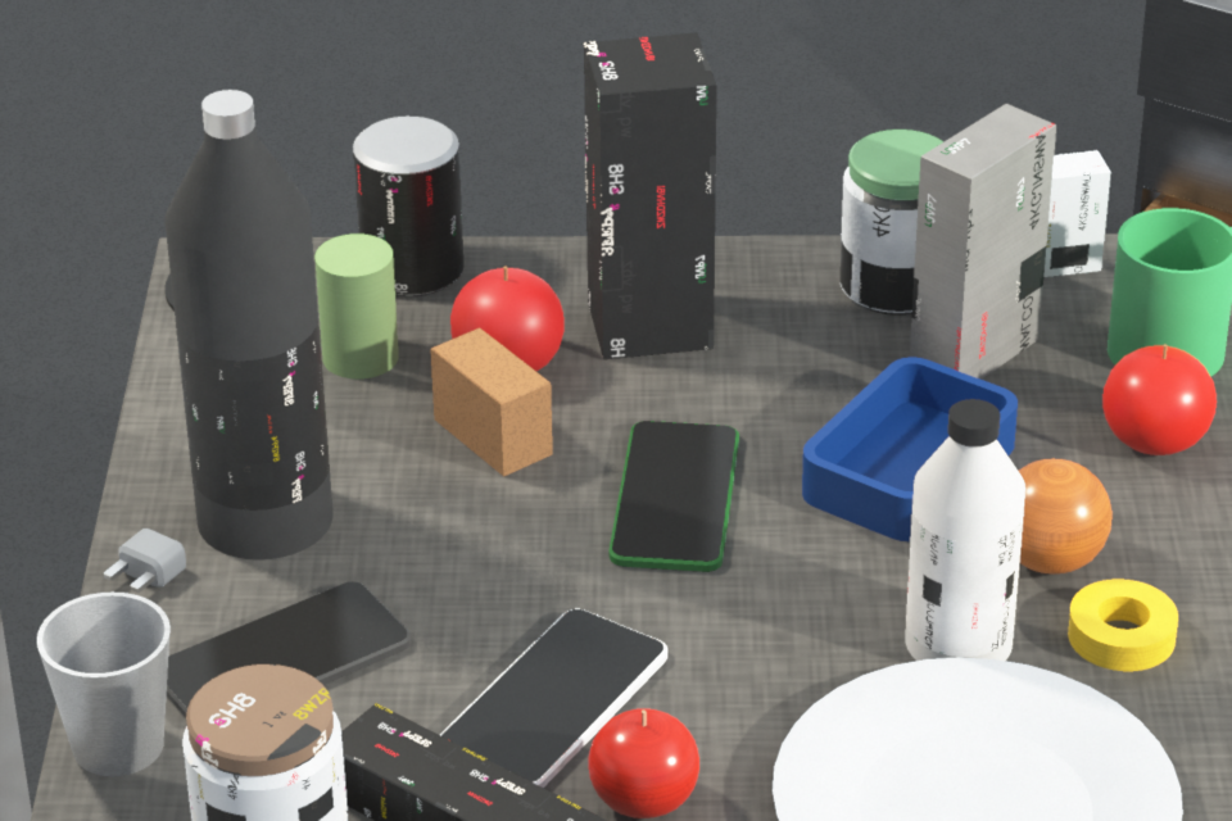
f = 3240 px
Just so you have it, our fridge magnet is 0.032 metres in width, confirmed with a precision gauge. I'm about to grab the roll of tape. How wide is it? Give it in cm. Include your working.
Depth ≈ 197.4 cm
Edges: (1069, 625), (1176, 625)
Apparent size = 1176 - 1069 = 107 px
Actual size = depth × apparent size / focal length = 197.4 × 107 / 3240 = 6.5 cm
